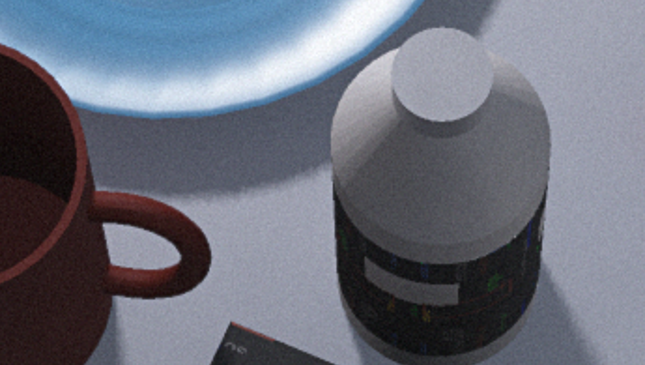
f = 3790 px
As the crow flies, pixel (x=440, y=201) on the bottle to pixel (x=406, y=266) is 0.04m.
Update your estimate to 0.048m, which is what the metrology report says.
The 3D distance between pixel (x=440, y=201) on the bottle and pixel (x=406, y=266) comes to 0.048m.
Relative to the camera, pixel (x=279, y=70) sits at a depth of 1.549m.
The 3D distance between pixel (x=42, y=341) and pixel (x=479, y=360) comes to 0.18m.
